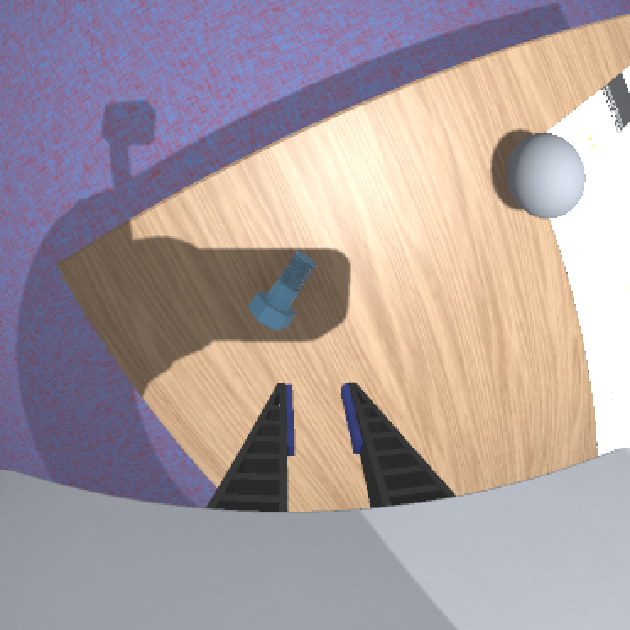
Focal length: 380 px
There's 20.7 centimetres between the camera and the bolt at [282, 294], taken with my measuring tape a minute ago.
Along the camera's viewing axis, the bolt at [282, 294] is 20.7 centimetres out.
